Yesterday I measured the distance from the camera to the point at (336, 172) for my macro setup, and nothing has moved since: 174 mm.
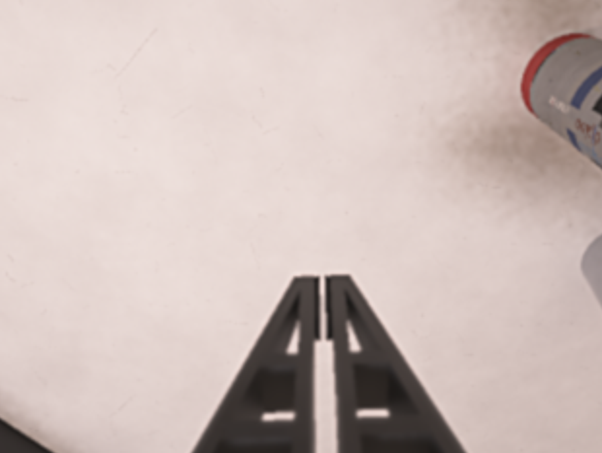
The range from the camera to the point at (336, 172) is 174 mm.
